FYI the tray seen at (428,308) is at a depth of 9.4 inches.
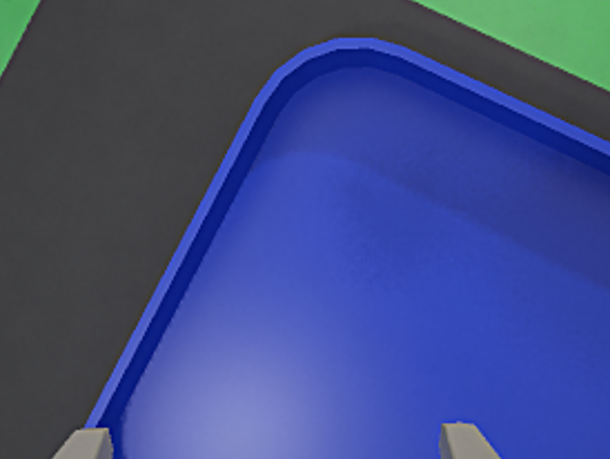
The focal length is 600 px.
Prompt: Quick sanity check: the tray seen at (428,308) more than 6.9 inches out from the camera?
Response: Yes

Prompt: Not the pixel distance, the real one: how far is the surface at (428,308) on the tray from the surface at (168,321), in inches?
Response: 4.2

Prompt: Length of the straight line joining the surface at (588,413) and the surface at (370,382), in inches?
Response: 3.2

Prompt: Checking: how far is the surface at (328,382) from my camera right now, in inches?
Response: 9.6

